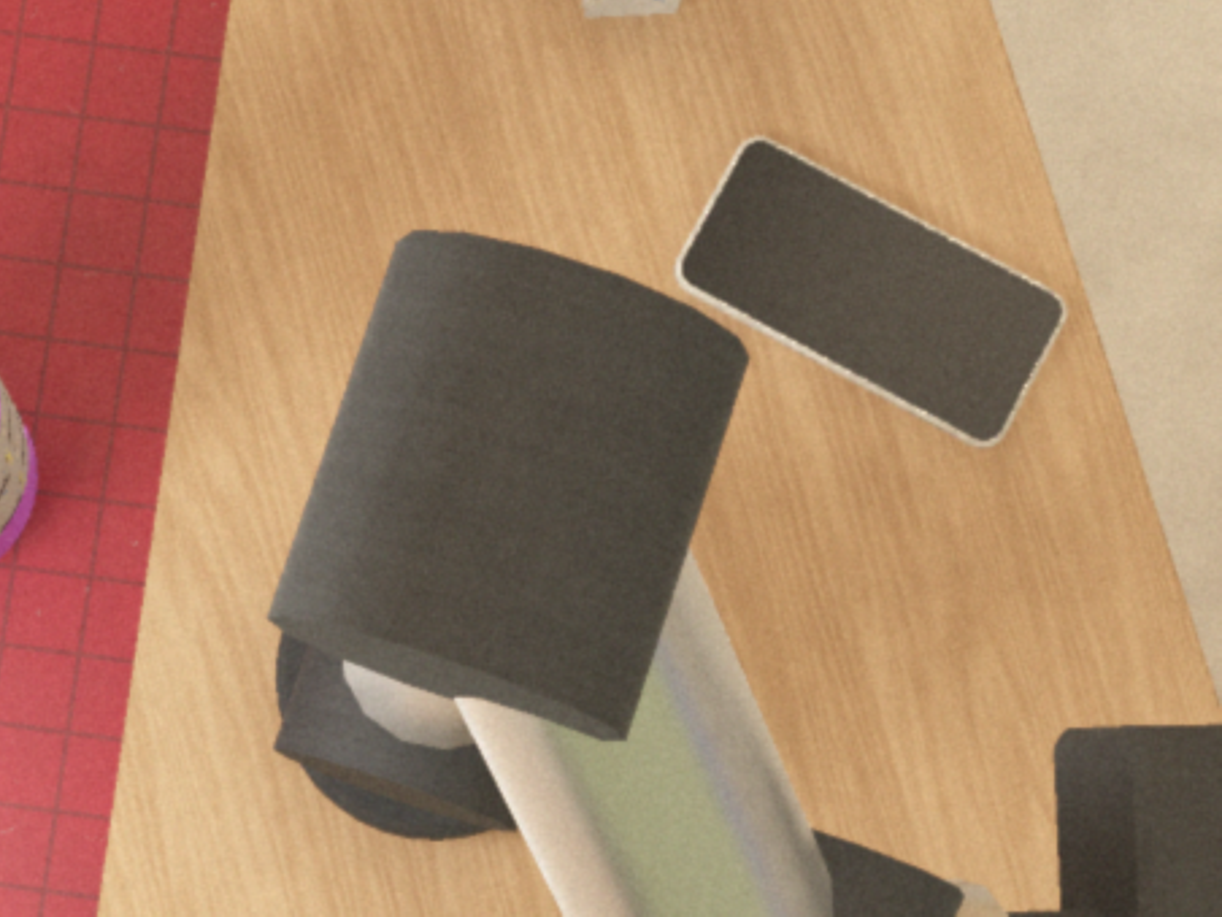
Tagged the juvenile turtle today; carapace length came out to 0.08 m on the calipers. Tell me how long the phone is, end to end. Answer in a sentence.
I'd put the phone at 0.15 m.
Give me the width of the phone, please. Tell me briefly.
0.07 m
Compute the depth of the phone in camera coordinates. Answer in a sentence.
I'd estimate 1.51 m.
